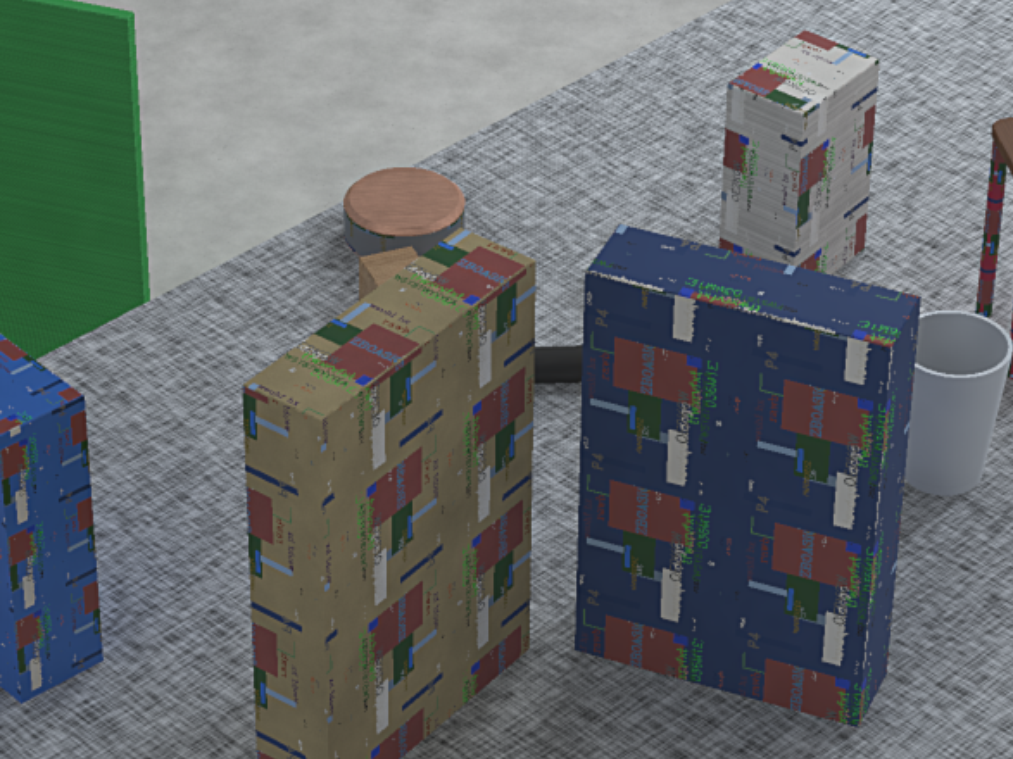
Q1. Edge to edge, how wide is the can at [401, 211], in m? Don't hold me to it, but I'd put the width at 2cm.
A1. 0.08

